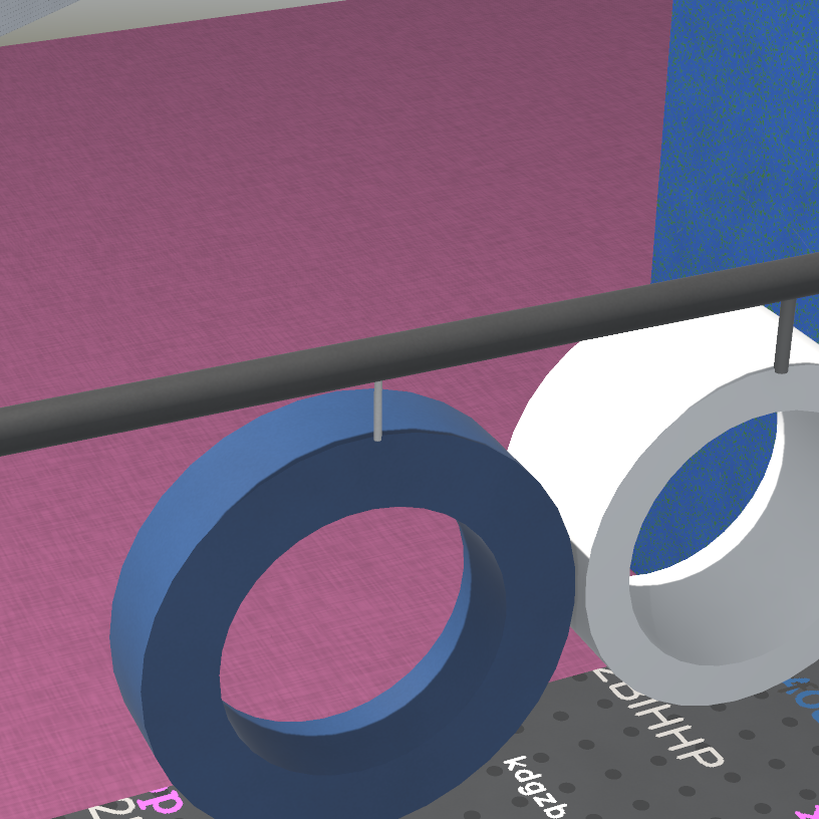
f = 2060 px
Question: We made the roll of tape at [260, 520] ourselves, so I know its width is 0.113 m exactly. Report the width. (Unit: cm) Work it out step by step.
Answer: Physical size = 11.3 cm (from the question)
There's nothing to calculate: the width is 11.3 cm.
